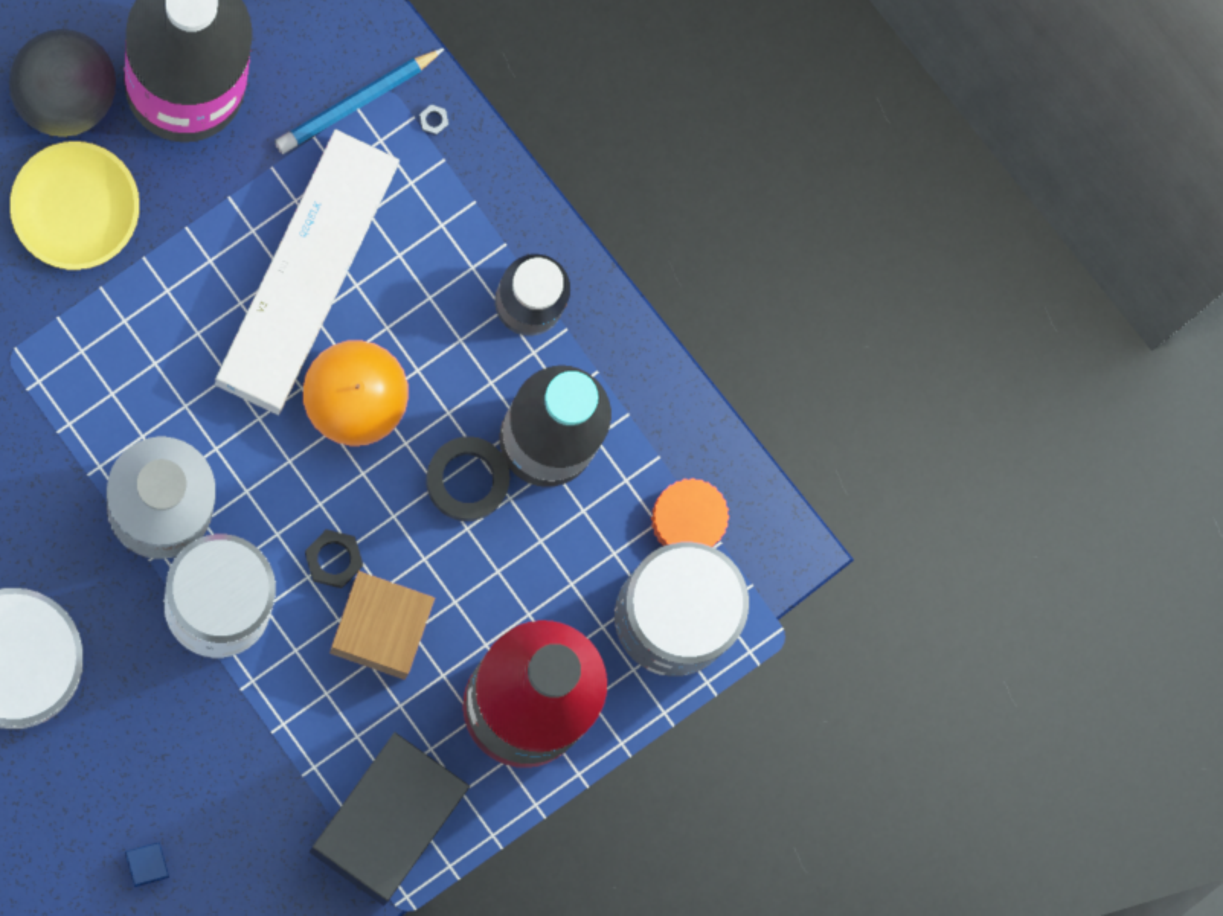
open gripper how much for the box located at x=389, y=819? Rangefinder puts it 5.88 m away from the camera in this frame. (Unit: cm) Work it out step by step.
Depth = 588.0 cm (your figure)
Endpoints: (352, 792), (425, 845)
Size in the image = sqrt((425 - 352)^2 + (845 - 792)^2) = 90 px
Focal length: about 7150 px
Real size = depth * size in the image / focal length = 588.0 * 90 / 7150 = 7.4 cm
